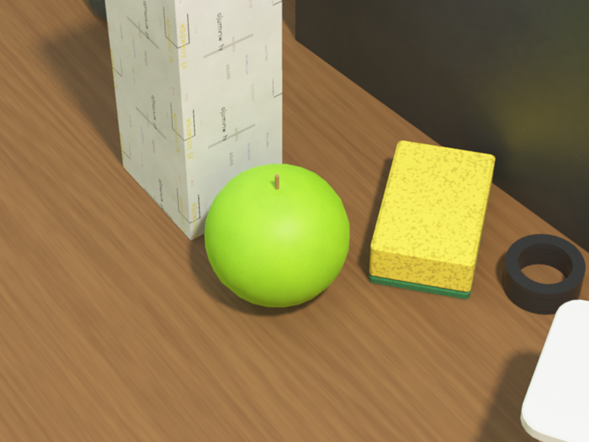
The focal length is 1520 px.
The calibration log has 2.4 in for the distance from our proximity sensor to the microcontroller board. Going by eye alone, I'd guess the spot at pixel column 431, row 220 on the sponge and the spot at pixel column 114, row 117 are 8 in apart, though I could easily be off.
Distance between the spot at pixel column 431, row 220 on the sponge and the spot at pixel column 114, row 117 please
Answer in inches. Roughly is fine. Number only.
9
